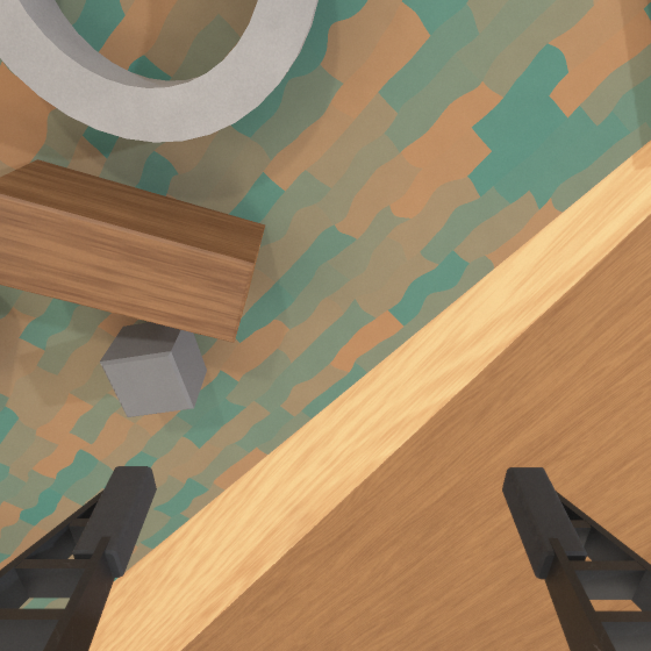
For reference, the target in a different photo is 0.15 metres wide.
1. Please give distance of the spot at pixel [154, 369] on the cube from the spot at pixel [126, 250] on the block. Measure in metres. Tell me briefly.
It's about 0.058 metres.
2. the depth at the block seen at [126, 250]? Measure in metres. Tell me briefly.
Close to 0.169 metres.
